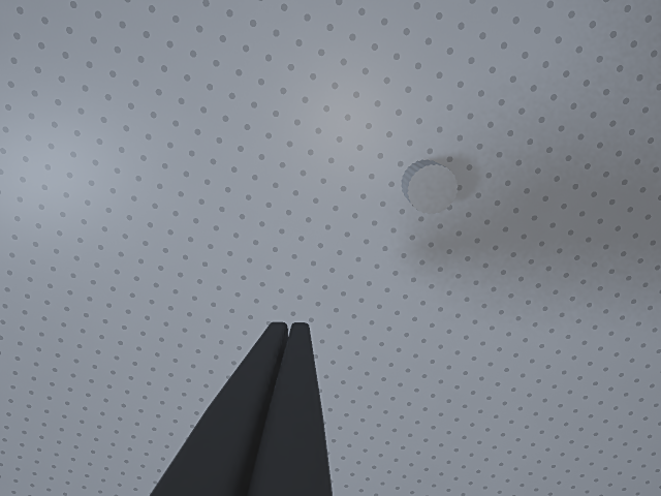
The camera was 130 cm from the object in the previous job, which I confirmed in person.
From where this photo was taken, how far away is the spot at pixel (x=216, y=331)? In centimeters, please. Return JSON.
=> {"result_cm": 18}
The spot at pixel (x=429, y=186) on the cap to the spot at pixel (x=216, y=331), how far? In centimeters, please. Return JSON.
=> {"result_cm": 11}
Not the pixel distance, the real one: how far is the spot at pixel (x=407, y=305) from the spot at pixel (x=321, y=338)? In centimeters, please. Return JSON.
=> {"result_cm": 4.1}
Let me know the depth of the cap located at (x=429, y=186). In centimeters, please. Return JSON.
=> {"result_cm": 14.4}
